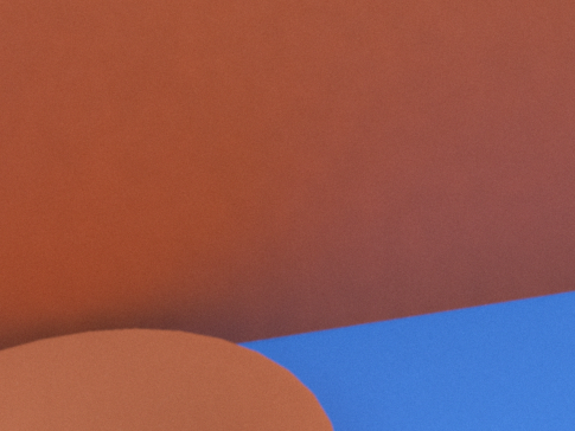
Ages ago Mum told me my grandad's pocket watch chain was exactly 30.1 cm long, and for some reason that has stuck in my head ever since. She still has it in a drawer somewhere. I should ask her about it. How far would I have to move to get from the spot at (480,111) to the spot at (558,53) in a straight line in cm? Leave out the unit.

3

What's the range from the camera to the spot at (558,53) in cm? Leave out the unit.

63.8

